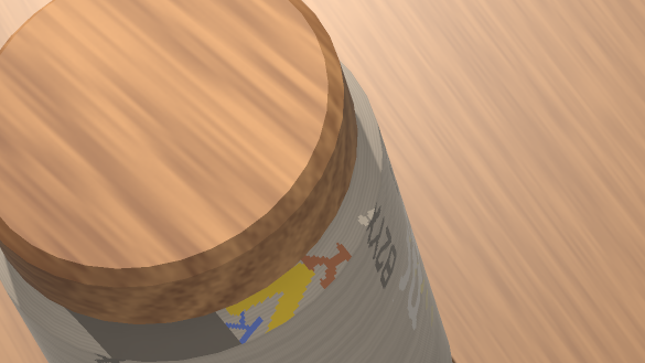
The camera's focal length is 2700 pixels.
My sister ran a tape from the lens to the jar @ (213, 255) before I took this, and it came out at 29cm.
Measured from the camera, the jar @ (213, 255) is 29cm away.
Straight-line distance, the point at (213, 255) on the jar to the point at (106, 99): 2.5cm.
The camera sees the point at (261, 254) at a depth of 29.3cm.
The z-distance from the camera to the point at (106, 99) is 30.3cm.
